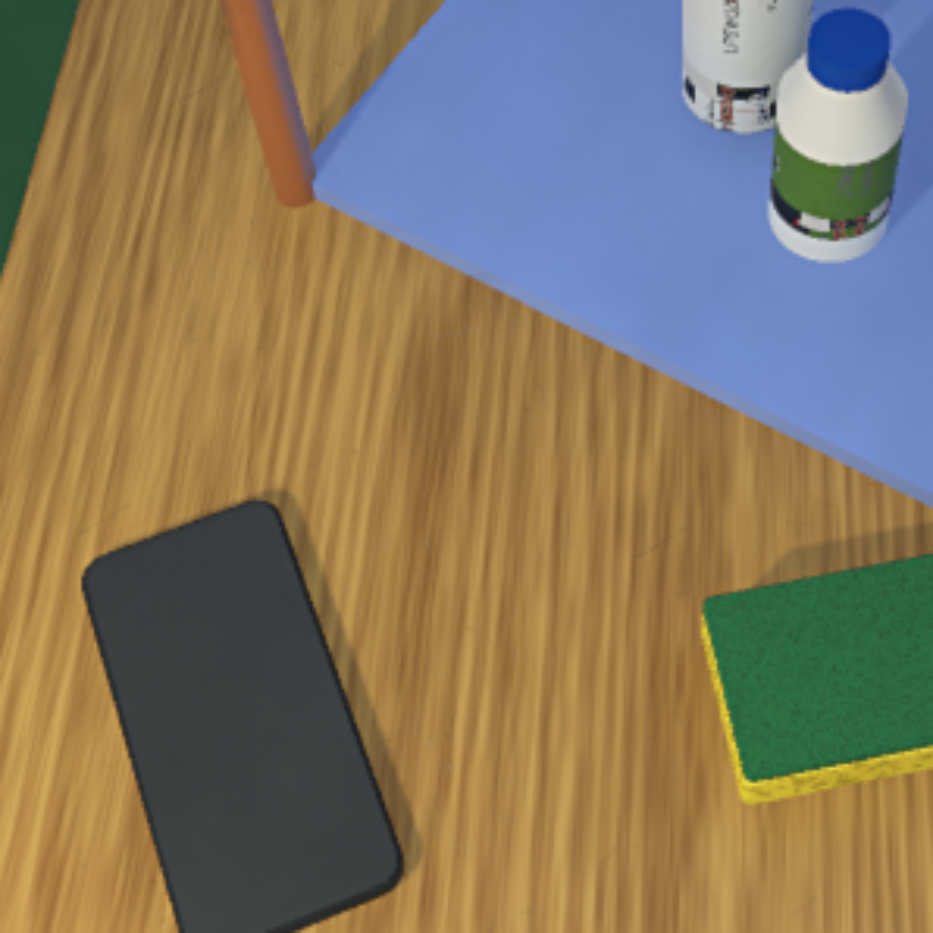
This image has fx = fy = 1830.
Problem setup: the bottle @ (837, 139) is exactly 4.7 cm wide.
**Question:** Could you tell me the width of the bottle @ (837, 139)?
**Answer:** 4.7 cm.

